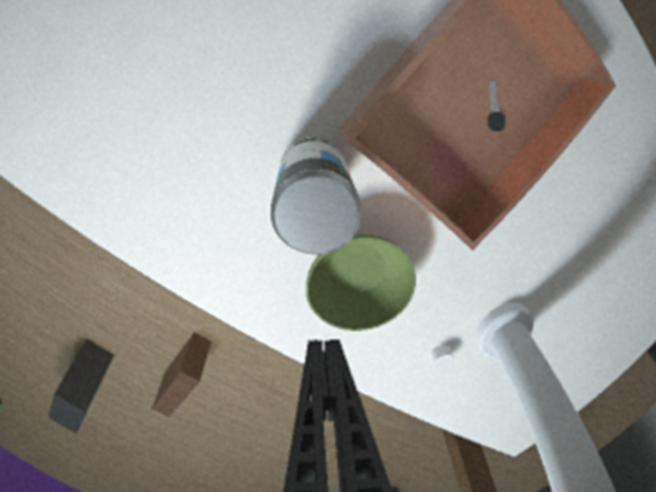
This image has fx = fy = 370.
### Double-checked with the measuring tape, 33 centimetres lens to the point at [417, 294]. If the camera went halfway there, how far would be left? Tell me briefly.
It works out to 16.5 centimetres.

